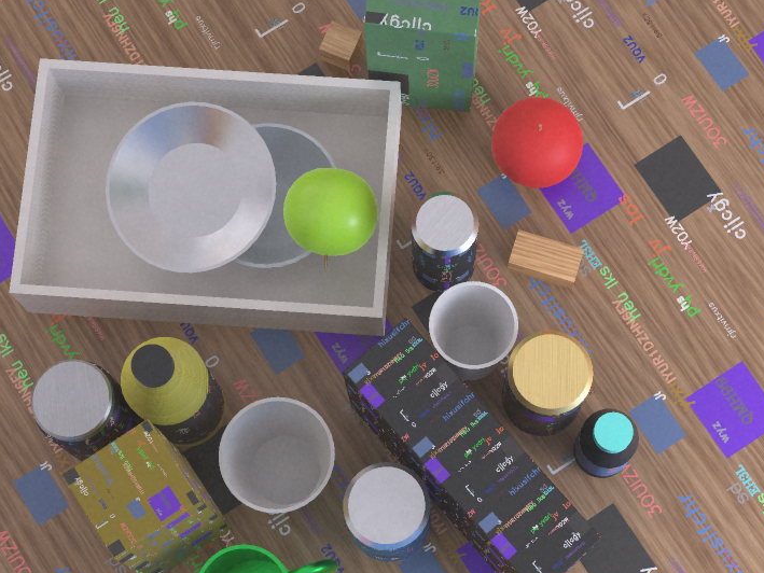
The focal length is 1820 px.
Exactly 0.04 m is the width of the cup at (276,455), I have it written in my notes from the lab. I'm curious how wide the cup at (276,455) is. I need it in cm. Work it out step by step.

True span = 4.0 cm, as given
There's nothing to calculate: the width is 4.0 cm.
